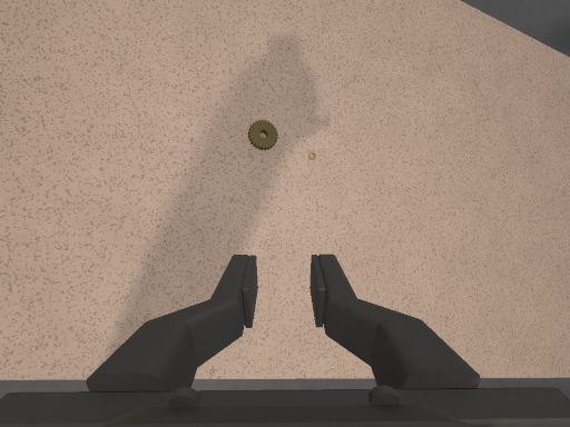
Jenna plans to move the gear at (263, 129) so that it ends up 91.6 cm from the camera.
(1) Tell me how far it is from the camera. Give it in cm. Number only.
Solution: 29.1
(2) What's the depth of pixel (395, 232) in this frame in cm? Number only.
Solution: 34.6
